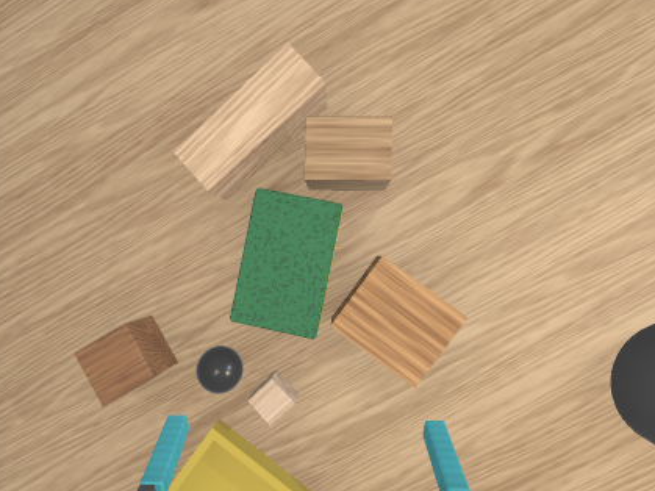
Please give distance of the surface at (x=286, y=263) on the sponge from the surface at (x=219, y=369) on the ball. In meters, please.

0.081

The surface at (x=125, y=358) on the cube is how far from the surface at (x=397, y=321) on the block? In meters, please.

0.172

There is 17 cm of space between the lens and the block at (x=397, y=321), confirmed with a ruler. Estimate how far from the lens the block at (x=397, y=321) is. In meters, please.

0.17

